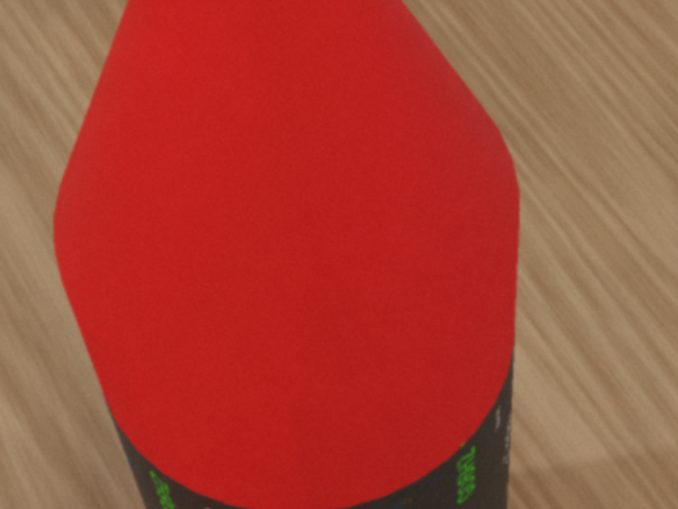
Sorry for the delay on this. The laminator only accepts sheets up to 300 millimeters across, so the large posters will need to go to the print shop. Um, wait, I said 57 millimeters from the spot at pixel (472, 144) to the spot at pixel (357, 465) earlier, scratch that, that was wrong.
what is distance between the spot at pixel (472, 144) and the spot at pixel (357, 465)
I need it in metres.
0.056m
